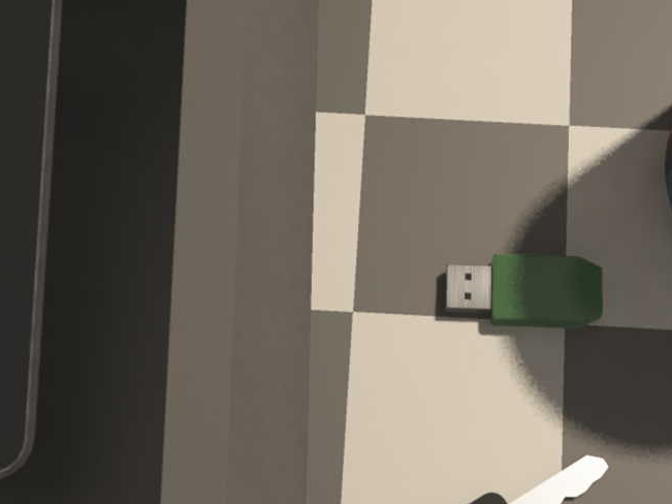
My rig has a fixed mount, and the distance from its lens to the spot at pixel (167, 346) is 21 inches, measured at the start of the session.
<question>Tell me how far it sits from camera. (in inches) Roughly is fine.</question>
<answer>21 inches.</answer>
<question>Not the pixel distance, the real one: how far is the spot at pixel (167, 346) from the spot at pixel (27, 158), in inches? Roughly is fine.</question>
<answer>4 inches.</answer>
